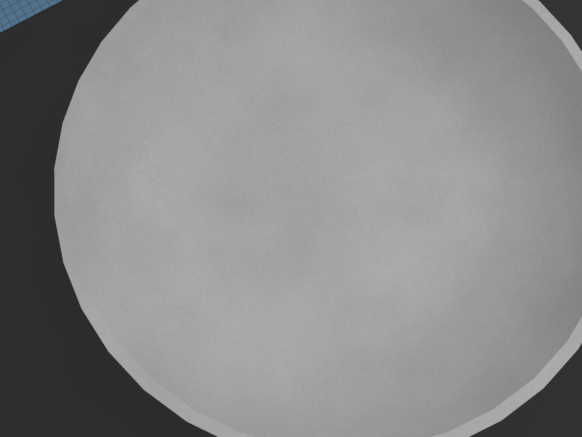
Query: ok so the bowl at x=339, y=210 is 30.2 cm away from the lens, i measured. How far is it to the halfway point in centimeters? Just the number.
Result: 15.1
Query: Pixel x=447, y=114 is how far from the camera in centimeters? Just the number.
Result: 31.2
